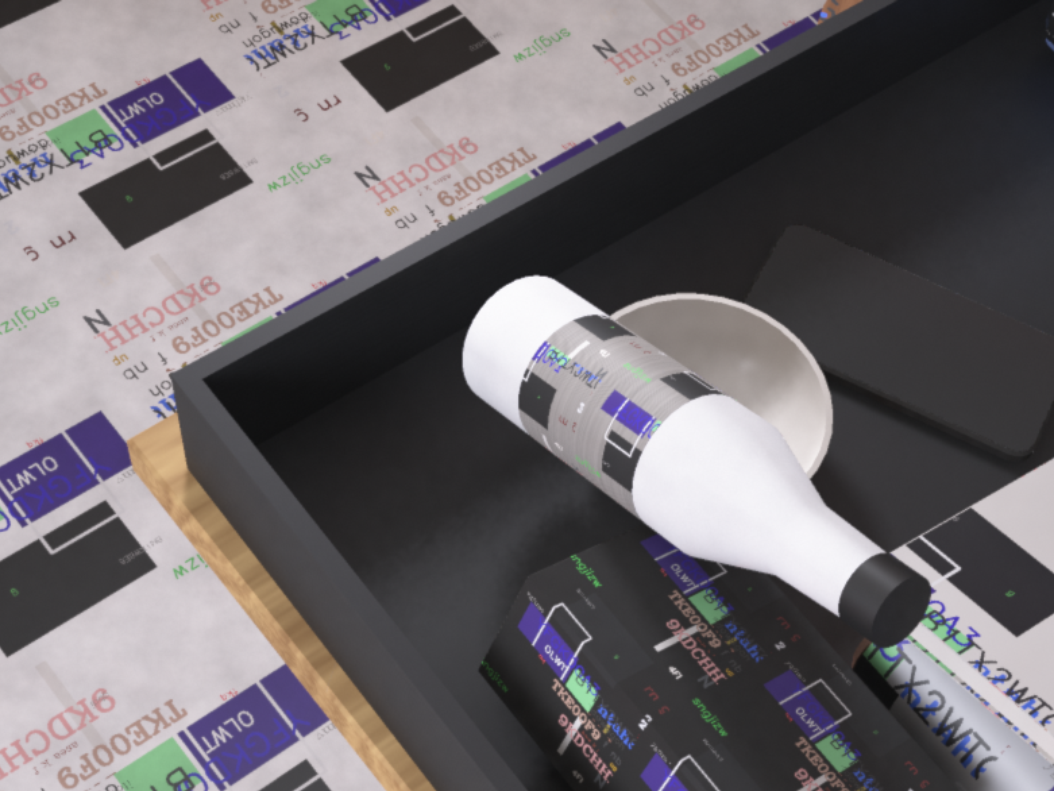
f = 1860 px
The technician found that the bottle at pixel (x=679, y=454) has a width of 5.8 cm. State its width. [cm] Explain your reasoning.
True size ~ 5.8 cm (from the question)
So the width is 5.8 cm.
